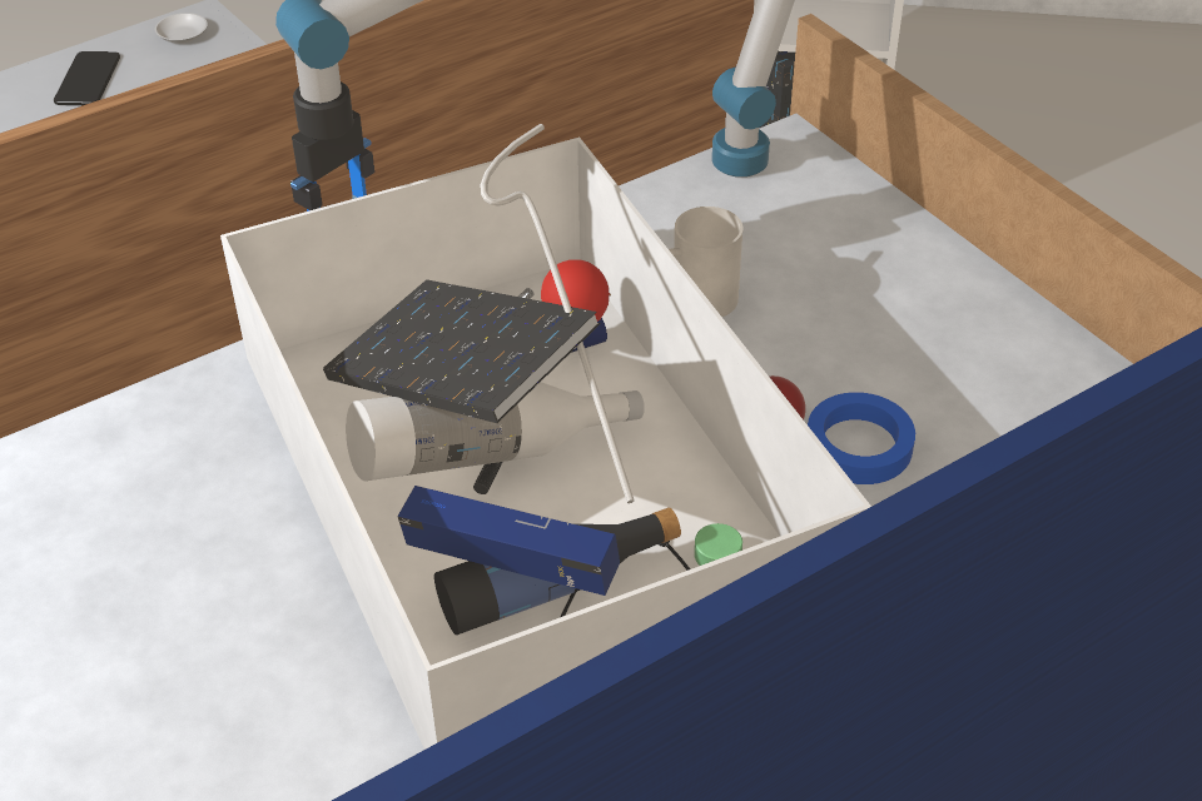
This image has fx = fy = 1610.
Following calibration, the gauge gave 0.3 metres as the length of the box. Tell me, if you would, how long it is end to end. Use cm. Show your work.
Physical size = 30.0 cm (as stated)
No estimate is needed, so the answer is 30.0 cm.
